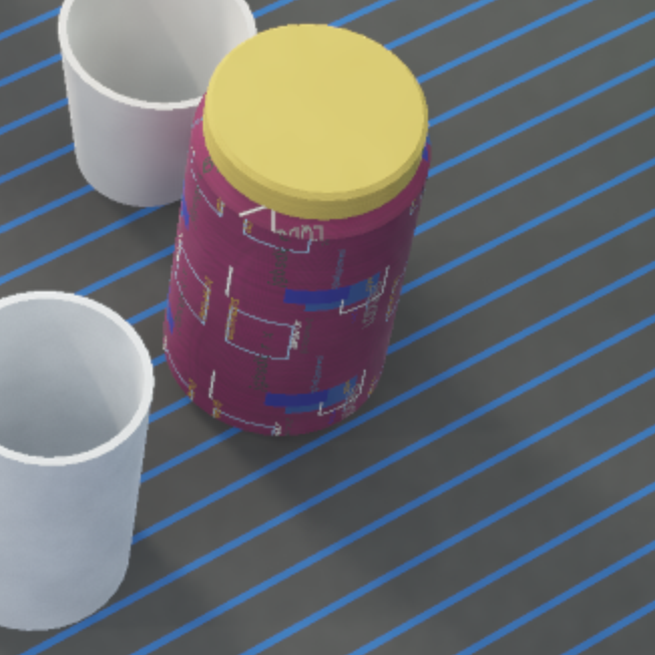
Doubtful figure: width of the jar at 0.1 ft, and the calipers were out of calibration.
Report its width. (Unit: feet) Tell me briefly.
Something like 0.3 ft.
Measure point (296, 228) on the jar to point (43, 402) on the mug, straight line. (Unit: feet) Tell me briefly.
Roughly 0.4 ft in a straight line.
